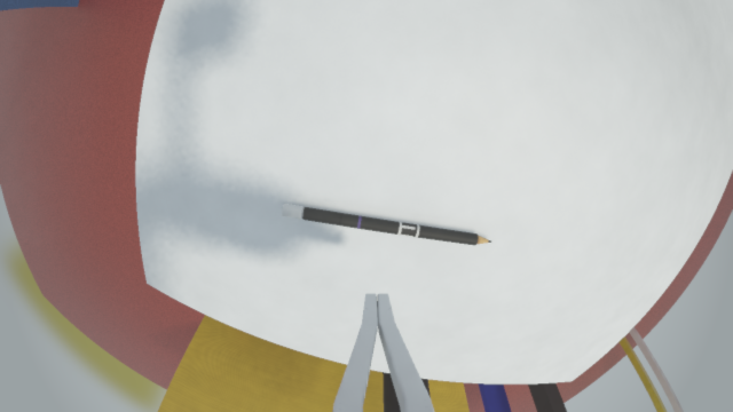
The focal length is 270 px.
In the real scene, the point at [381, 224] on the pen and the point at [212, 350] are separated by 21.5 inches, point to point.
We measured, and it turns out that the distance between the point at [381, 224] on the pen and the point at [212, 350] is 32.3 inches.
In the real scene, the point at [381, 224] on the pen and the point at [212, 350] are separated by 32.3 inches, point to point.
